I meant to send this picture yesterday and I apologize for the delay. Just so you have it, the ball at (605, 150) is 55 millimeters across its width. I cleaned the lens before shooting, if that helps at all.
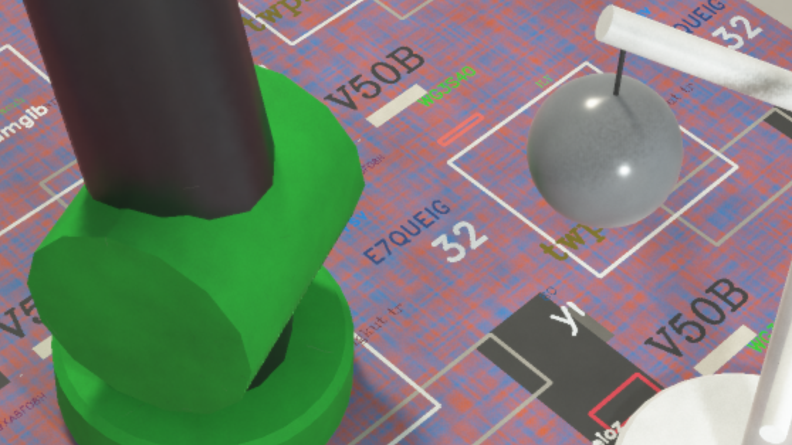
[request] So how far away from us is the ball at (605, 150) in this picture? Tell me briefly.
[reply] The depth is 747 millimeters.
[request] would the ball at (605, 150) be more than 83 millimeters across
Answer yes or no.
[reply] no
